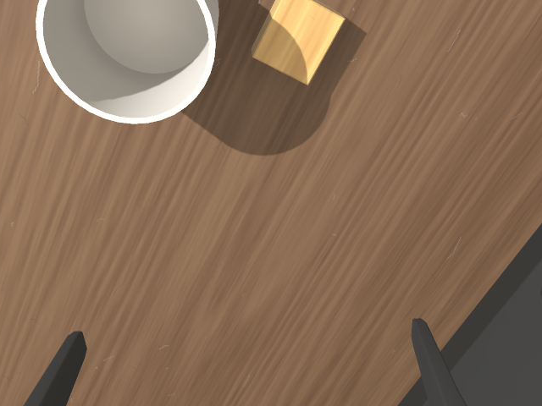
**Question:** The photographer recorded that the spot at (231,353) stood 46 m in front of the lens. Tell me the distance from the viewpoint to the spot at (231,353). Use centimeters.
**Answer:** That 46 m doesn't fit this picture. I'd estimate 46.2 centimetres.

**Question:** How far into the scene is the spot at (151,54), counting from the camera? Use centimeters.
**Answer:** About 33.9 centimetres.

